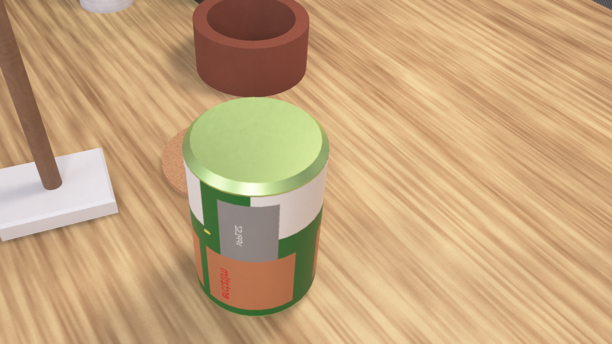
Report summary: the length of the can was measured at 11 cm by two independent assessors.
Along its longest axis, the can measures 11 cm.
